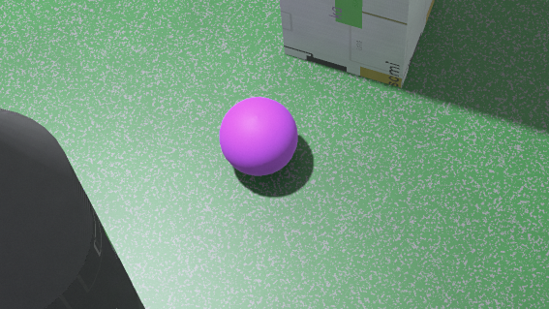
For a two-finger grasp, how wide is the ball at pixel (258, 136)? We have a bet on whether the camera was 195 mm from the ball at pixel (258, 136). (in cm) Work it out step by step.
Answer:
Distance ~ 58.5 cm
Edges: (230, 164), (286, 108)
Span in pixels = sqrt((286 - 230)**2 + (164 - 108)**2) = 79 px
Focal length ~ 1100 px
Physical span = distance * span in pixels / focal length = 58.5 * 79 / 1100 = 4.2 cm
